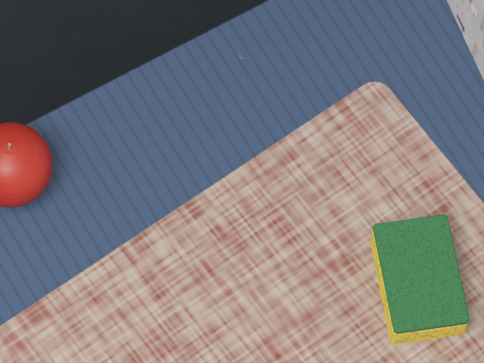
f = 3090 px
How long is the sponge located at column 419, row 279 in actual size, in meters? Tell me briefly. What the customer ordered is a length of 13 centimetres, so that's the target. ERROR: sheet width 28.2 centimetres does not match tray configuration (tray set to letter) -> About 0.11 m, I think.
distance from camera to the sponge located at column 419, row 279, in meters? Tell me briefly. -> Depth: 2.64 m.
